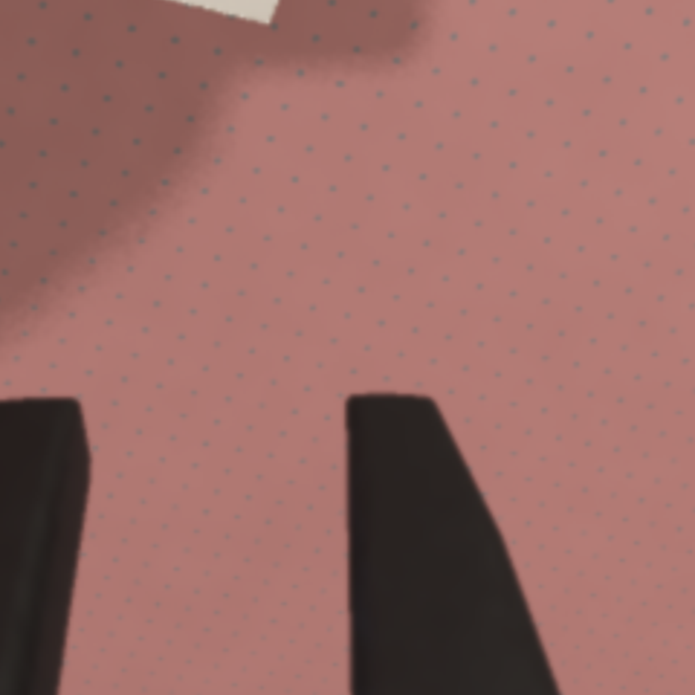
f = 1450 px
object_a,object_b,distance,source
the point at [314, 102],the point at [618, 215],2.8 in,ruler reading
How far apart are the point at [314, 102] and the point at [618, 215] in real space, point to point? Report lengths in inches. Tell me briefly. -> The stated value is 2.8 in.
